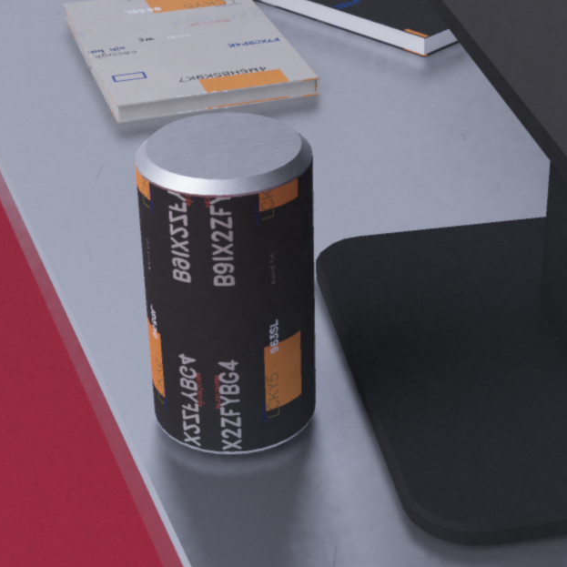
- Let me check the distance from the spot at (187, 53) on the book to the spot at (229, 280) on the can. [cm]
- roughly 41 centimeters
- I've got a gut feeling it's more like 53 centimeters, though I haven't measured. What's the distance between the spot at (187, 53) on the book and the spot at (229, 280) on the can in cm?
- Straight line: 41 centimeters.
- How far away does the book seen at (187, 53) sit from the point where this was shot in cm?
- 90.5 centimeters, roughly.
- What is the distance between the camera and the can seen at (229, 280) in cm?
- Looks like 52.4 centimeters.
